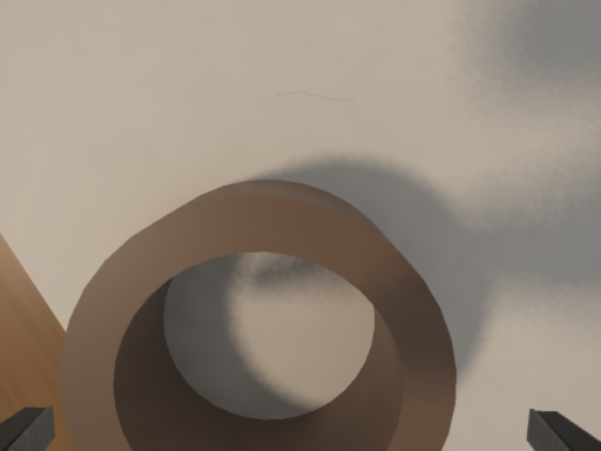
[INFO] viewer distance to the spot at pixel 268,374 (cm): 17.7
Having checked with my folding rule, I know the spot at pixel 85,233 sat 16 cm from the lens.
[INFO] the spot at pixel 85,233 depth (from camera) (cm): 16
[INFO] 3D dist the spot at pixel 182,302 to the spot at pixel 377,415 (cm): 7.3
